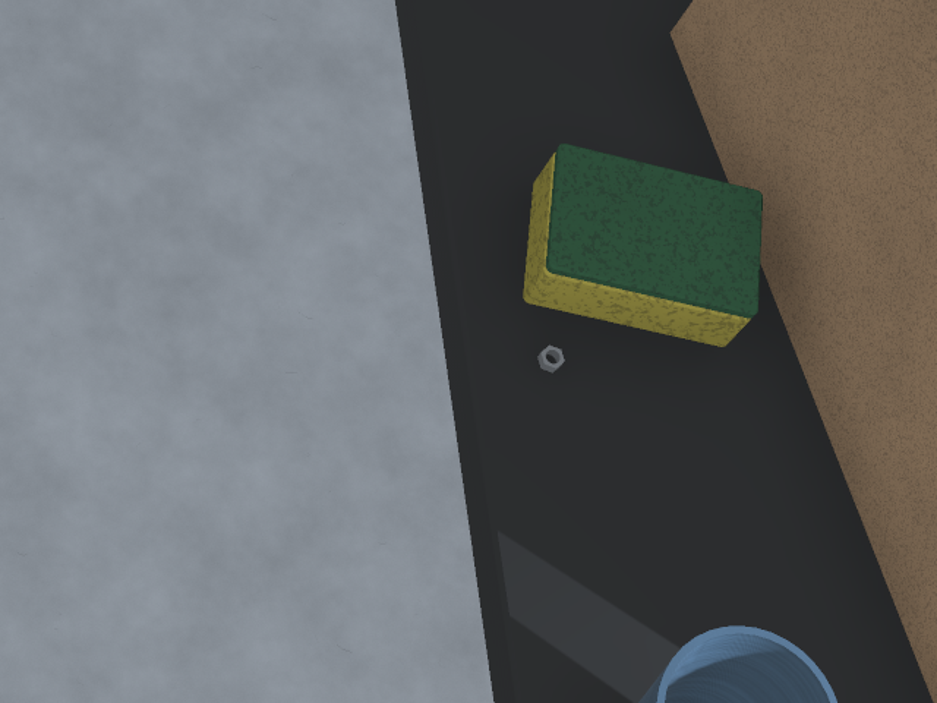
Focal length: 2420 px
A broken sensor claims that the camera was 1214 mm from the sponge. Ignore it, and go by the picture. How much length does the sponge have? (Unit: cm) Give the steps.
Depth ≈ 105.9 cm
Edges: (530, 219), (758, 271)
Size in the image = √((758 - 530)² + (271 - 219)²) = 234 px
Physical size = depth · size in the image / focal length = 105.9 · 234 / 2420 = 10.2 cm
